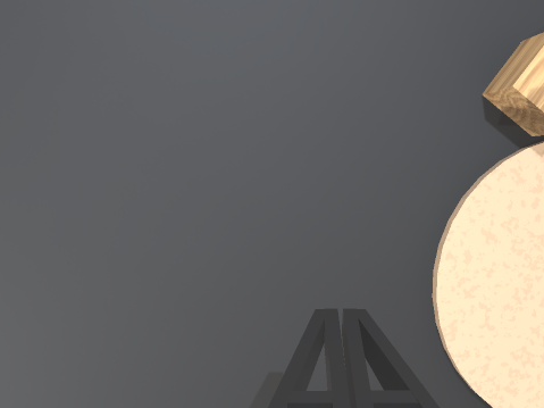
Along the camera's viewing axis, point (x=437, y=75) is 20 cm out.
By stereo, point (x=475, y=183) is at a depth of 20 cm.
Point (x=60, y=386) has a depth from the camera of 19 cm.
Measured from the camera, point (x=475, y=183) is 20 cm away.
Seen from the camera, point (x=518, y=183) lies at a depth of 20 cm.
